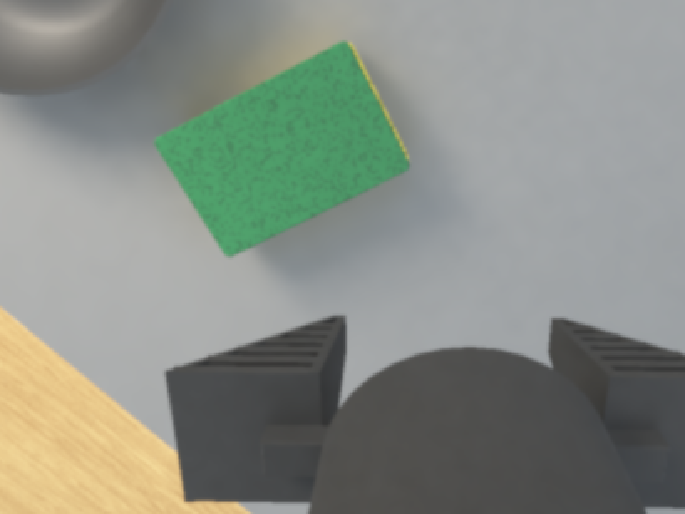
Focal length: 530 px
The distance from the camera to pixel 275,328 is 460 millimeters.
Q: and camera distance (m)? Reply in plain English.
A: That's 0.46 meters.
